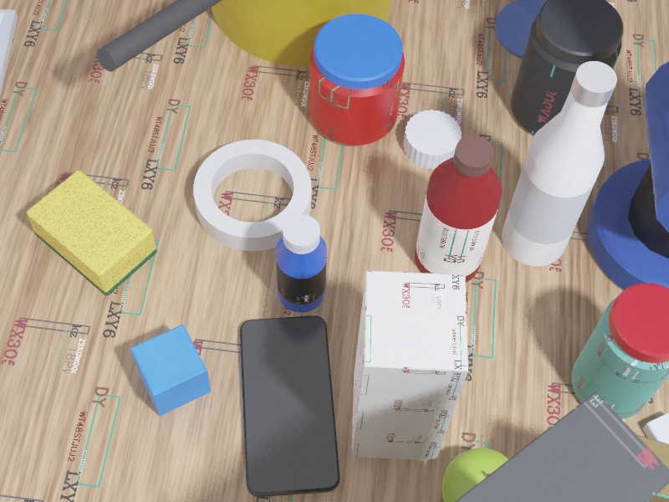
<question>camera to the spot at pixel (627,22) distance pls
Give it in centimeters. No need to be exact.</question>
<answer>Approximately 109 cm.</answer>
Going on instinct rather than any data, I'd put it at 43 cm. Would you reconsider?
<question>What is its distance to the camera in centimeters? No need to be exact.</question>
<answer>Roughly 109 cm from the viewpoint.</answer>
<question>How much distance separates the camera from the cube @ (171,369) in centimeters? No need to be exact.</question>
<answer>Approximately 82 cm.</answer>
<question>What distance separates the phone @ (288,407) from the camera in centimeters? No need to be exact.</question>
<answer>That's 85 cm.</answer>
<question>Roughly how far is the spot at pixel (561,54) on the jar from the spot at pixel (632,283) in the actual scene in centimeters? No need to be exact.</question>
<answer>Just about 21 cm.</answer>
